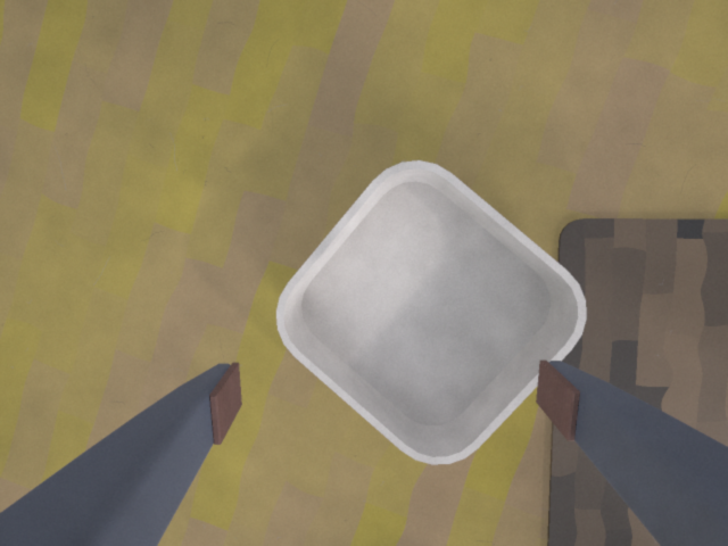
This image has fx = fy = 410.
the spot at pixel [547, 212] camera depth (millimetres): 220
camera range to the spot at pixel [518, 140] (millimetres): 220
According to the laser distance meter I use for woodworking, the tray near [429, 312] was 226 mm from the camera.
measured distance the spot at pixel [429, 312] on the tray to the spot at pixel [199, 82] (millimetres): 185
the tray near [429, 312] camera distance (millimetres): 226
